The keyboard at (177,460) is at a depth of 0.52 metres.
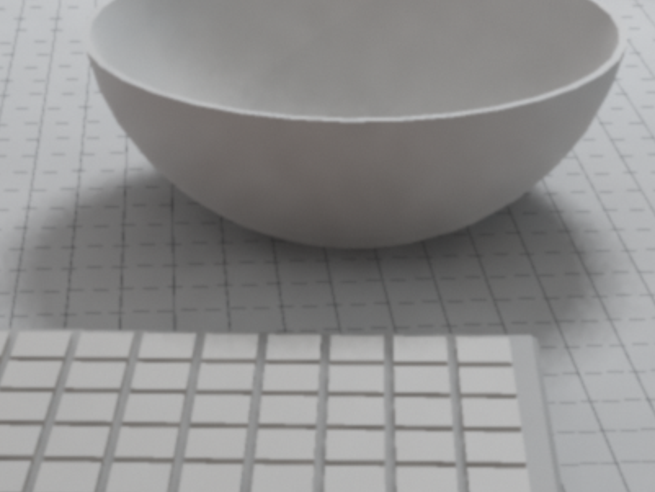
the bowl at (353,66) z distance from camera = 0.77 metres.
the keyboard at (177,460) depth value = 0.52 metres.
